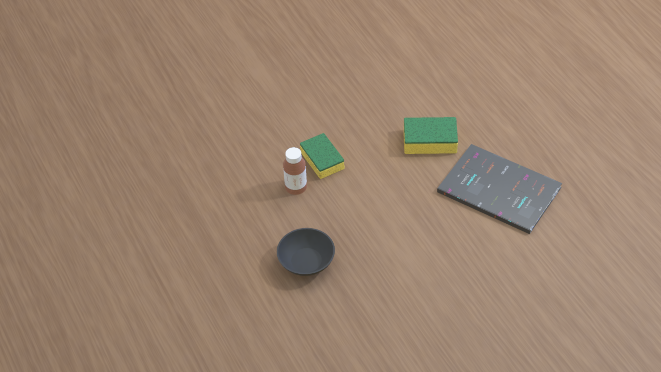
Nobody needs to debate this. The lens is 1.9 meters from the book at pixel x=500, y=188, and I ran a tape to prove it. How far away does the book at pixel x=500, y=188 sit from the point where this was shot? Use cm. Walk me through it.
Distance from the camera: about 190.0 cm (your figure)
There's nothing to calculate: the depth is 190.0 cm.
